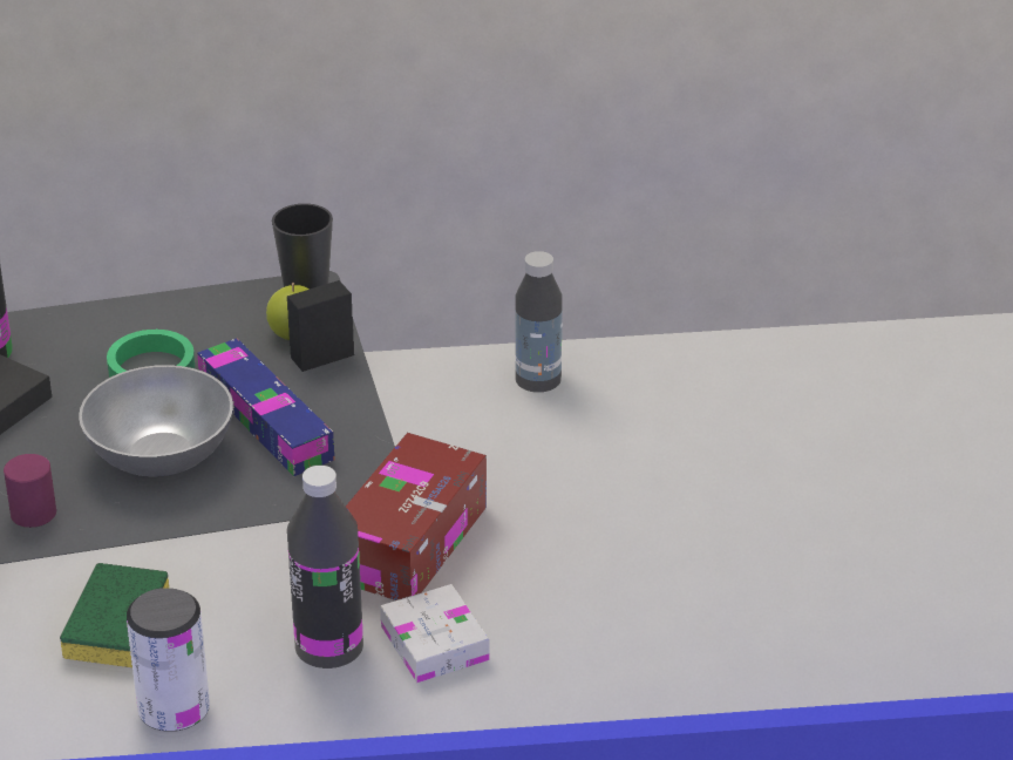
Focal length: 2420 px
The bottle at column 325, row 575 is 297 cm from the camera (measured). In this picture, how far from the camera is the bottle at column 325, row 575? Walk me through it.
Distance ≈ 297.0 cm (given)
Answer: 297.0 cm
